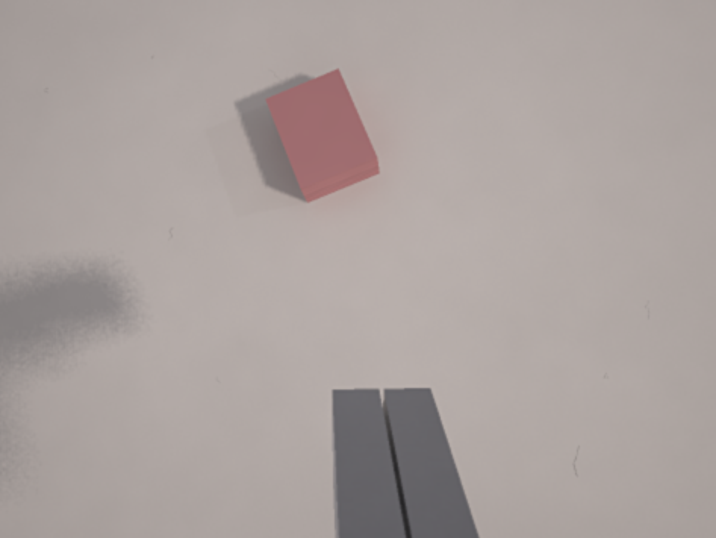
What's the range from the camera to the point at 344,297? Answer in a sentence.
The distance between the lens and the point at 344,297 is 0.21 metres.
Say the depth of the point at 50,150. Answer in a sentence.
The point at 50,150 is at a depth of 0.231 metres.
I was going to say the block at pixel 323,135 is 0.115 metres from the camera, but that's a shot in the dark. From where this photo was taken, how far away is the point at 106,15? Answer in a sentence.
The camera is separated from the point at 106,15 by 0.242 metres.
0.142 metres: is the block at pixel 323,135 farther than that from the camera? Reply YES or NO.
YES
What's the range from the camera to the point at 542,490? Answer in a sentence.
The point at 542,490 is at a depth of 0.192 metres.
